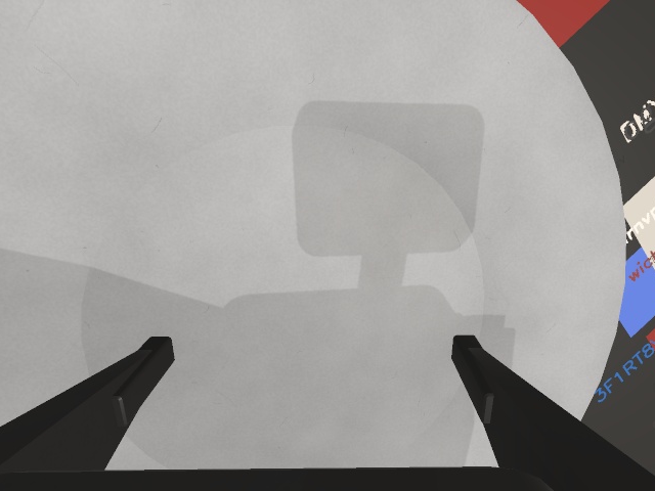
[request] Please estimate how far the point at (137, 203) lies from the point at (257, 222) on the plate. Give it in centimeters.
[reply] About 3.4 cm.
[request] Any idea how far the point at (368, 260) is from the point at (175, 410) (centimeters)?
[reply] About 8.4 cm.
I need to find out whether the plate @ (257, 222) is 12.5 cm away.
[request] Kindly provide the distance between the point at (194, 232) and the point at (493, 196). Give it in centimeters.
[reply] About 10 cm.
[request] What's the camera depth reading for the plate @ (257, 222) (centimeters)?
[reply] About 11.9 cm.
